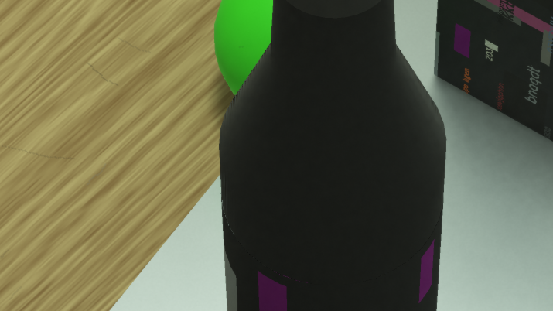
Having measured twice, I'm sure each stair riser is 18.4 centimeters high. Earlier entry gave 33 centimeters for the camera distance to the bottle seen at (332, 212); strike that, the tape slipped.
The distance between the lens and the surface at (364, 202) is 77.5 centimeters.
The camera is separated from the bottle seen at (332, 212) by 77.6 centimeters.
